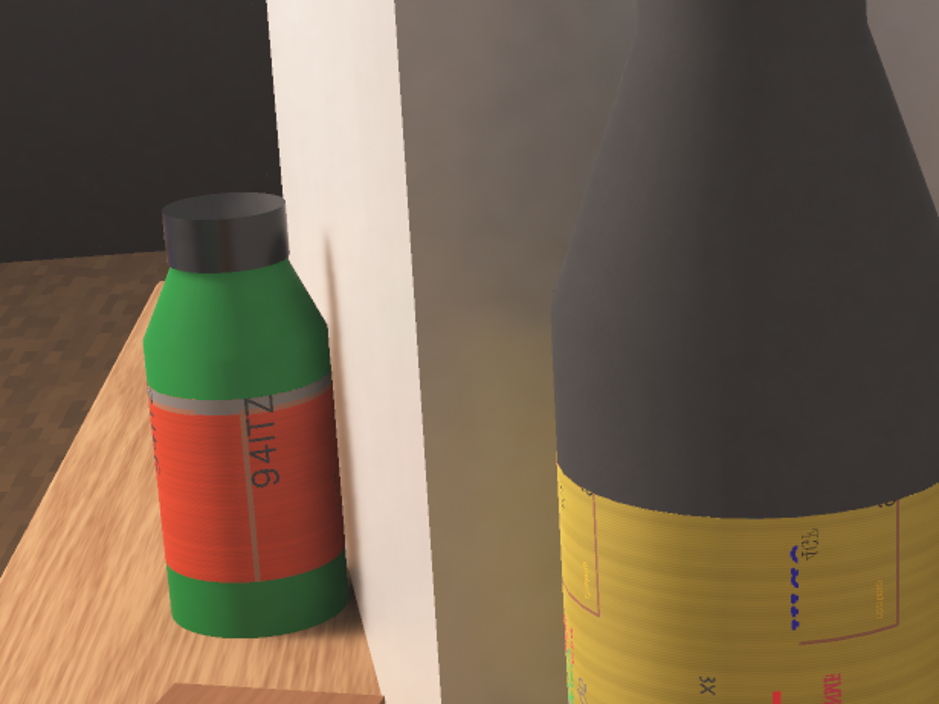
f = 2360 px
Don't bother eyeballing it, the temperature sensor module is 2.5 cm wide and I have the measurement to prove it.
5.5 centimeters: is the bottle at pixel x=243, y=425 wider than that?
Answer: no
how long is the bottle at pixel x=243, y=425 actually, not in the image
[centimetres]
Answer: I make the bottle at pixel x=243, y=425 about 10.9 centimeters.
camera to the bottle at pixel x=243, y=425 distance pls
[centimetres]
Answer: Its depth is about 56.9 centimeters.
